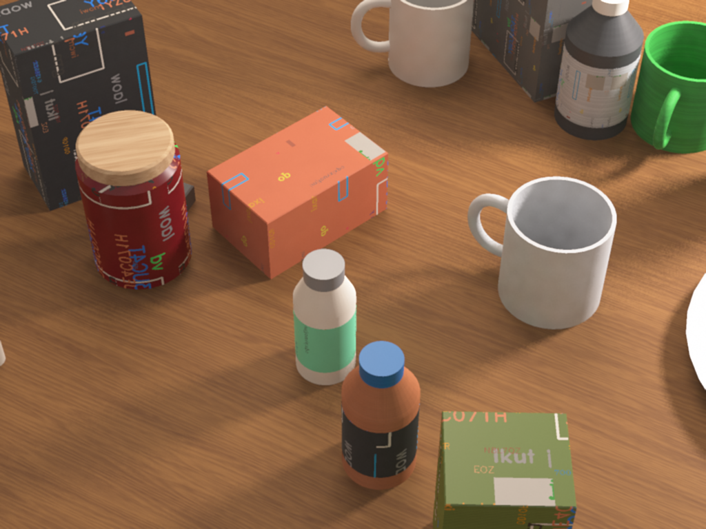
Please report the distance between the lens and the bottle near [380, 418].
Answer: about 87.4 cm
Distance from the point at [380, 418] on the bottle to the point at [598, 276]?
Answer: about 23.8 cm
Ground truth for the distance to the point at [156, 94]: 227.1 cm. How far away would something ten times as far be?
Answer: 2271 cm
